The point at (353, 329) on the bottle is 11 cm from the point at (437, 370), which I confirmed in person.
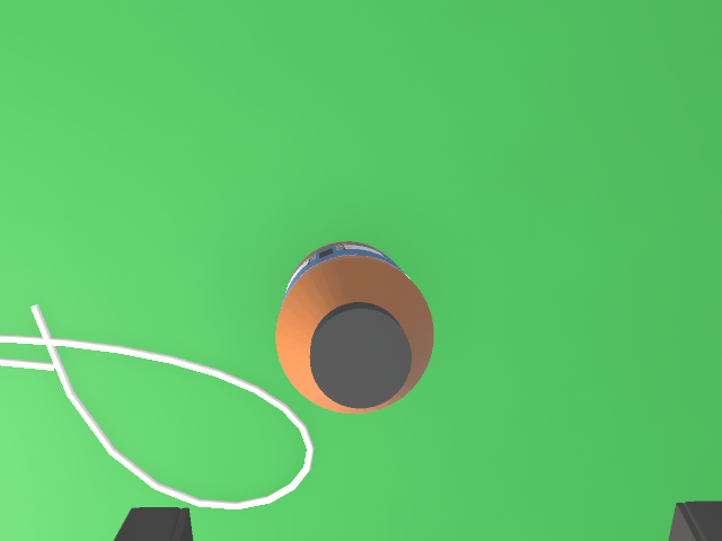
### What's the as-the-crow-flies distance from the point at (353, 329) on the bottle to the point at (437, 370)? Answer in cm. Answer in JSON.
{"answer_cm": 11}

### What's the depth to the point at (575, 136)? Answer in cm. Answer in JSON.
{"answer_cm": 29.9}

